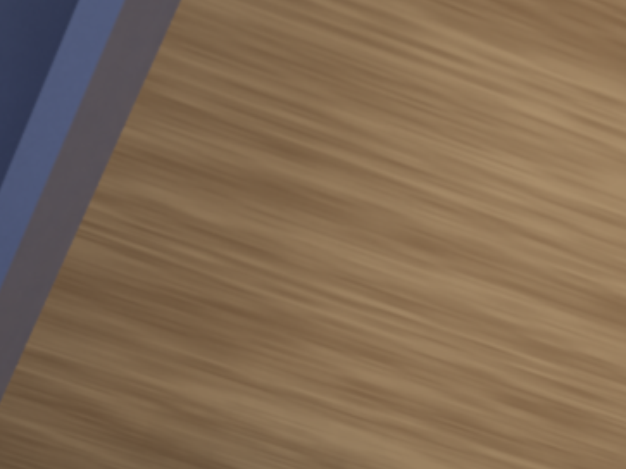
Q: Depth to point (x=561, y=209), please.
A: 25.1 centimetres
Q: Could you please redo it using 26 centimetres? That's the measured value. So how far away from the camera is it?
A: 26 centimetres
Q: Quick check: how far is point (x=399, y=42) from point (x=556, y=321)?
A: 8.1 centimetres
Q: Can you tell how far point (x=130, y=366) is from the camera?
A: 27.8 centimetres
